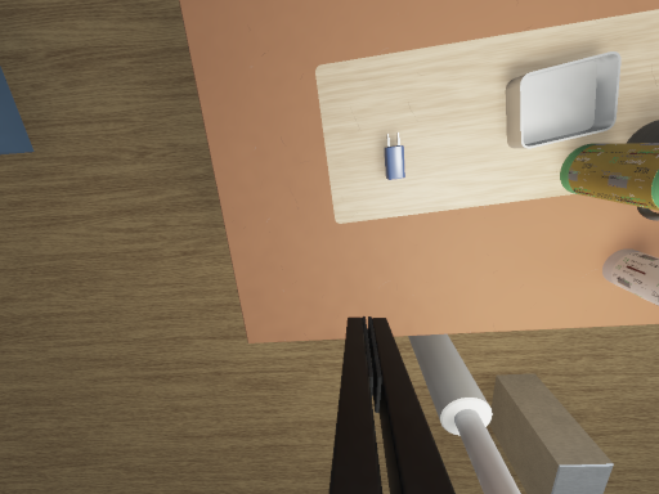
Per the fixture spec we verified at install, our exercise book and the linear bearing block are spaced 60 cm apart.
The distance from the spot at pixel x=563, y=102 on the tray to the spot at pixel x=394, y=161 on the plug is 21.7 cm.
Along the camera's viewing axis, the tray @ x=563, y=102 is 35.4 cm out.
